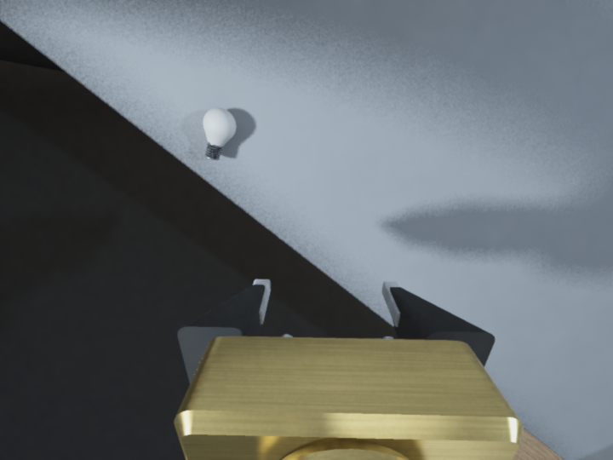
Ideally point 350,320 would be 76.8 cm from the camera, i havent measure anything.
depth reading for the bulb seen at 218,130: 19.1 cm.
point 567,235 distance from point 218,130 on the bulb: 34 cm.
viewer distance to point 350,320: 69.7 cm.
